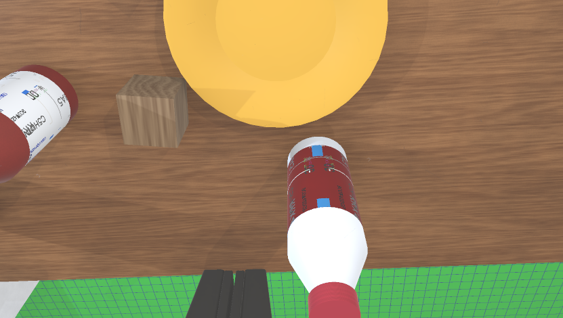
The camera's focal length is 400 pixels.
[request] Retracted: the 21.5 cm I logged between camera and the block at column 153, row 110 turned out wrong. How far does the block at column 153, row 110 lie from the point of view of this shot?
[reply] 29.6 cm
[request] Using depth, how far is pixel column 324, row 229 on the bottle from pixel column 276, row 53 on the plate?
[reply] 14.3 cm
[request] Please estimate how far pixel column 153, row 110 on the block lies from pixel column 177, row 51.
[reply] 4.8 cm
